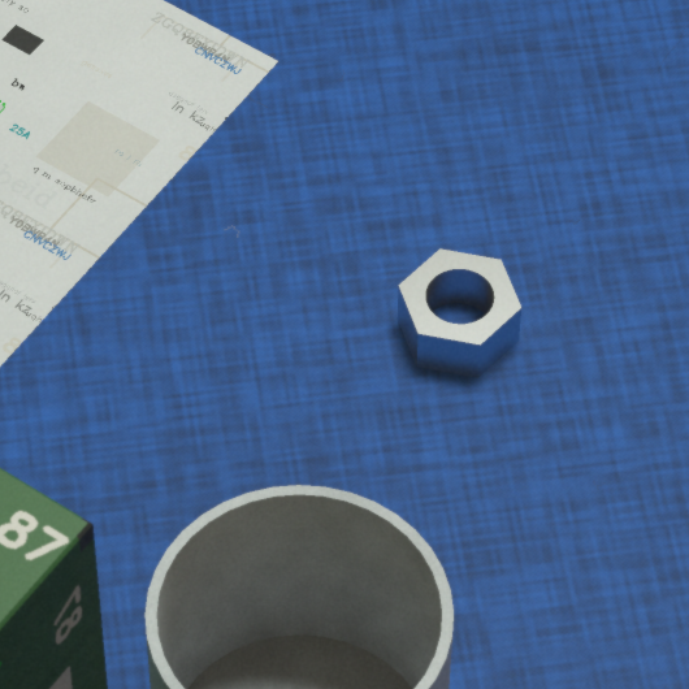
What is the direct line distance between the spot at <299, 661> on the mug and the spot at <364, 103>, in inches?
8.1
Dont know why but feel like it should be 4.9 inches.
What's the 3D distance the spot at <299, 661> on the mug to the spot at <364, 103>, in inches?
8.1
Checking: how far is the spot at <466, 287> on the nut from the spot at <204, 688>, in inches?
6.1
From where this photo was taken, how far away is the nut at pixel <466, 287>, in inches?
42
